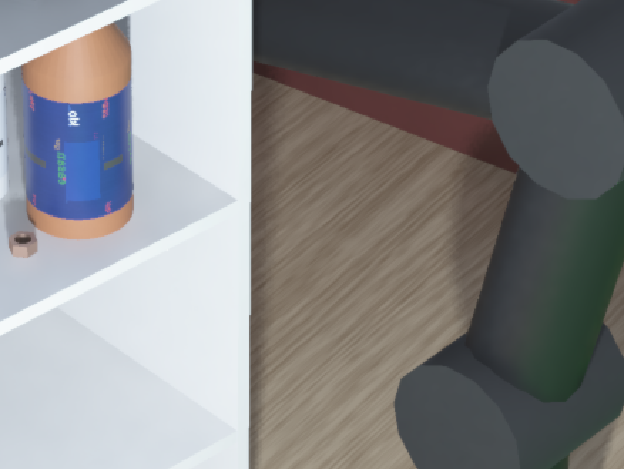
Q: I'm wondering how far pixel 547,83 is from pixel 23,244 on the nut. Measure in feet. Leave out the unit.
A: 1.1
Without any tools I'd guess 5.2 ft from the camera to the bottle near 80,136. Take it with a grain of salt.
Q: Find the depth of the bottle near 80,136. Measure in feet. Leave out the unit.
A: 7.8
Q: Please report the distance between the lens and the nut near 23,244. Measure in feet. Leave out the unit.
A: 7.8
